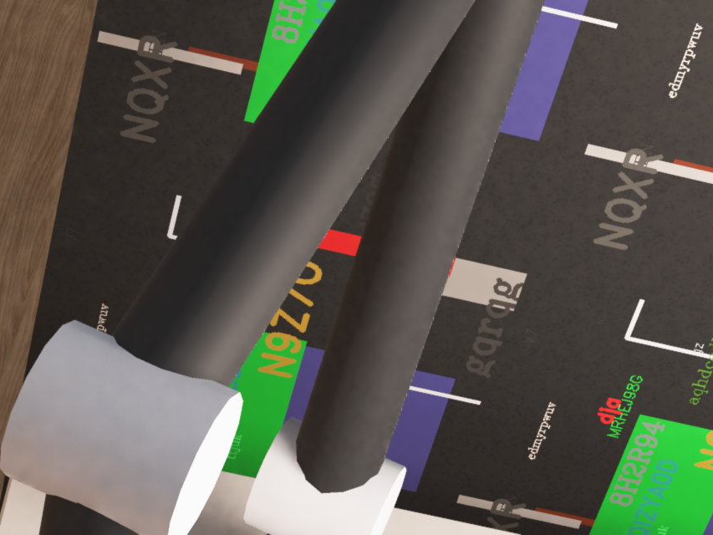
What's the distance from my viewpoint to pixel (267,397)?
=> 165 centimetres
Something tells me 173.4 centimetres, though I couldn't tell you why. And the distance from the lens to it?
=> 165 centimetres
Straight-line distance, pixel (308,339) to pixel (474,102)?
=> 43.9 centimetres
